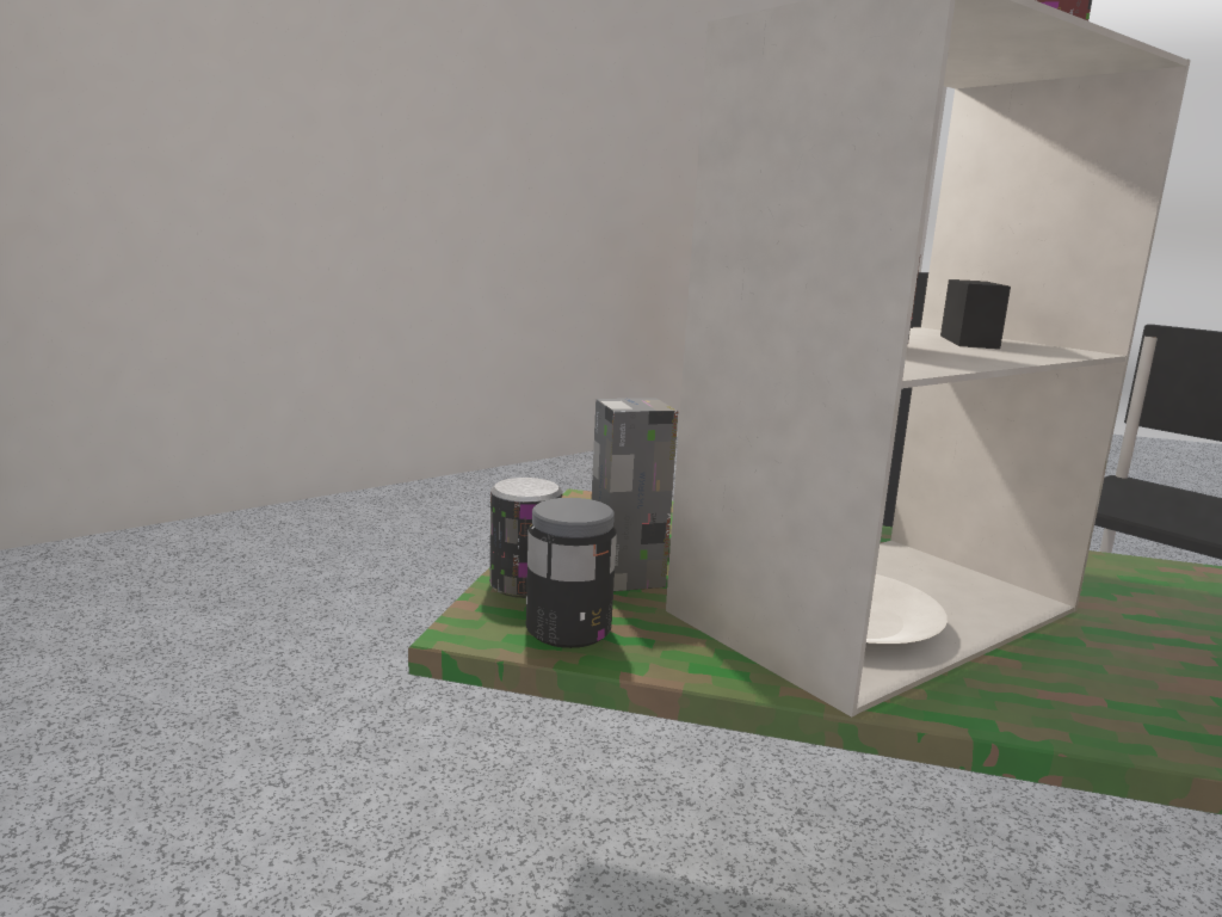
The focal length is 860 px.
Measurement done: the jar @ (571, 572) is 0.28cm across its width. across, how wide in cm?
I think there's been a mix-up: it looks like 7.8cm, not 0.28cm.
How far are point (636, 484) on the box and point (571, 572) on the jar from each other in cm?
Roughly 15.9cm.
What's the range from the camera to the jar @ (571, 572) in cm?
Roughly 76.5cm.
